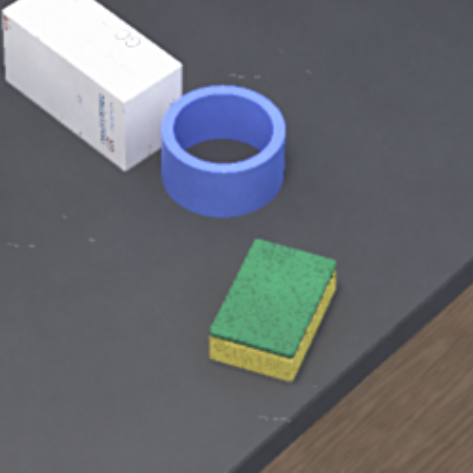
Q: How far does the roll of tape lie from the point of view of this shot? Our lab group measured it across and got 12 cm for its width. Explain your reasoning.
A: Physical size ≈ 12.0 cm (your figure)
Endpoints: (162, 151), (283, 151)
Size in the image = 283 - 162 = 121 px
Focal length ≈ 2940 px
Distance = focal length * physical size / size in the image = 2940 * 12.0 / 121 = 291.6 cm
